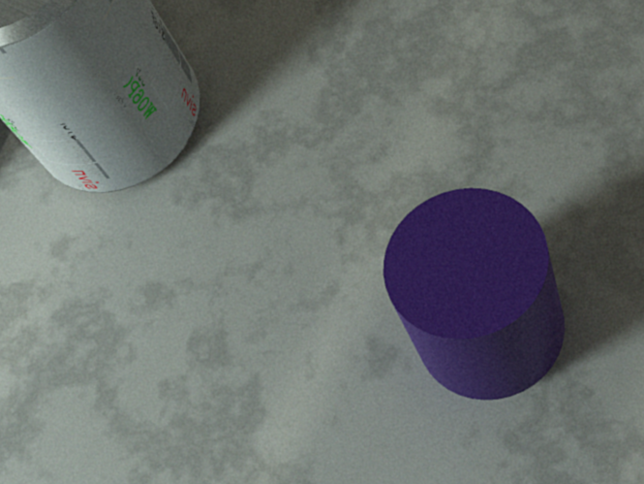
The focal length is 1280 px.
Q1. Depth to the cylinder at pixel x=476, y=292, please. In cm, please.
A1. 40.6 cm.

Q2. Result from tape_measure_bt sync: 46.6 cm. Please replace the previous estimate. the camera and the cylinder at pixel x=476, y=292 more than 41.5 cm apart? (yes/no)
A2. Yes.

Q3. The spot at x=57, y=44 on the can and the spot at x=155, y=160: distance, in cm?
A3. 9.6 cm.

